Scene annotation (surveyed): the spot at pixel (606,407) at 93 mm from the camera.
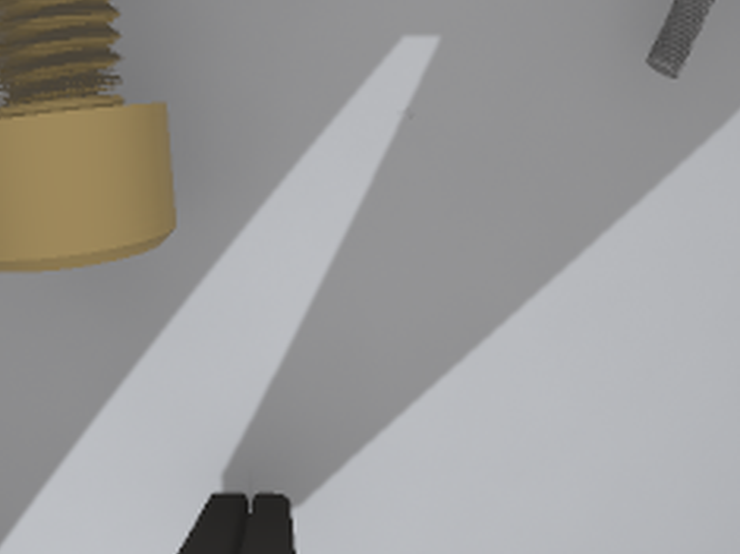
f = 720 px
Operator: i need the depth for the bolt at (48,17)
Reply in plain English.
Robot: 60 mm.
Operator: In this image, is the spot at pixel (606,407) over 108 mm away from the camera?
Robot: no
